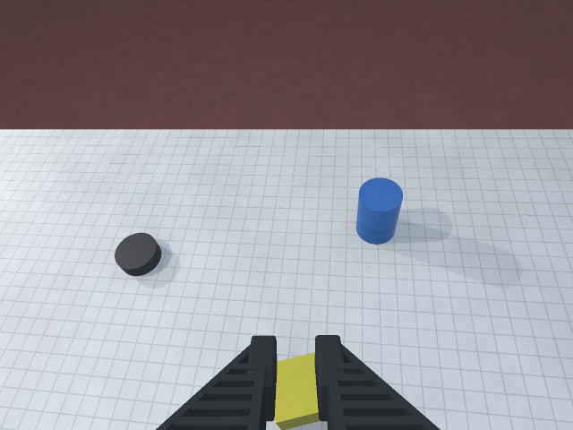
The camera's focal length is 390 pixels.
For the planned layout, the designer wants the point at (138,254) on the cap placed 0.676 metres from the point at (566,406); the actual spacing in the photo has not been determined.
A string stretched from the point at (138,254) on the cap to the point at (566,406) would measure 0.305 metres.
